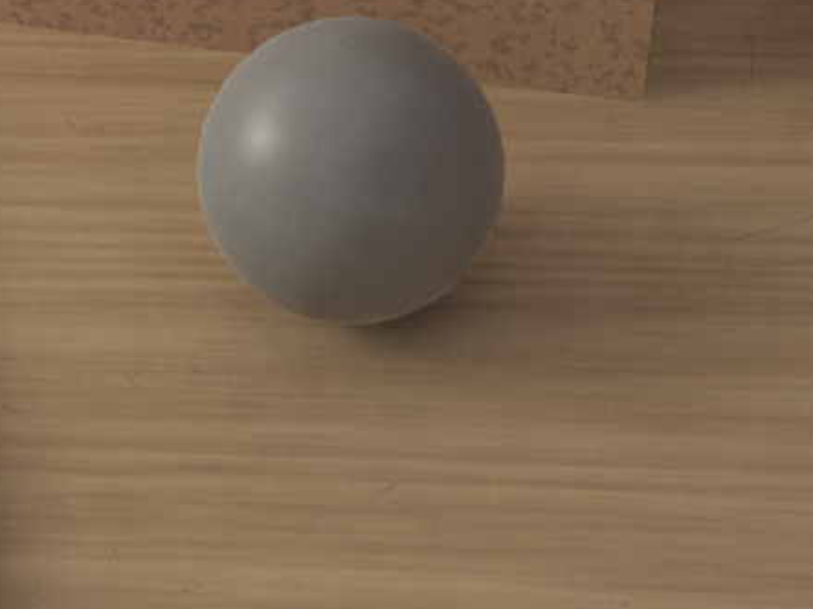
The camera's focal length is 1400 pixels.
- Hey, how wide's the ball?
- 5.4cm
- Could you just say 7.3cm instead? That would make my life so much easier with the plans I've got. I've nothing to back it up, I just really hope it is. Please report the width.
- 5.4cm
